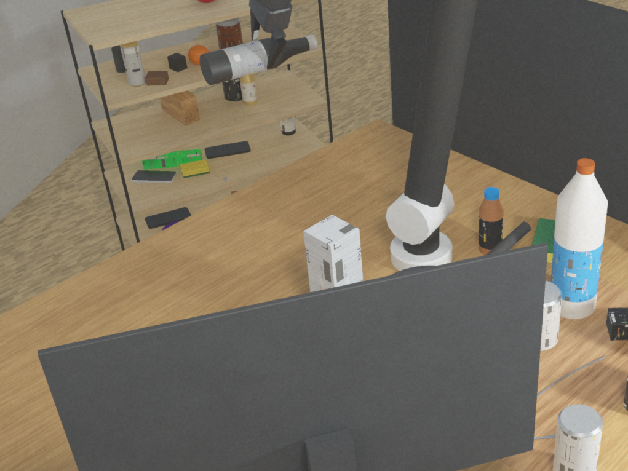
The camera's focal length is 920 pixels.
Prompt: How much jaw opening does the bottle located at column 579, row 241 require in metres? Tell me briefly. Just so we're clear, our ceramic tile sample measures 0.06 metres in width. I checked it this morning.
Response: It's about 0.09 metres across.

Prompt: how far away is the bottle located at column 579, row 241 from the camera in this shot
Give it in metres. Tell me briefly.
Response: 1.62 metres, roughly.

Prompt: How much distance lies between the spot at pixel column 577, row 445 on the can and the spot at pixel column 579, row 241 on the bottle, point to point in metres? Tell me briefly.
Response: Just about 0.41 metres.

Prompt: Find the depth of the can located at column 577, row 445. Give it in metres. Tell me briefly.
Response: About 1.33 metres from the camera.

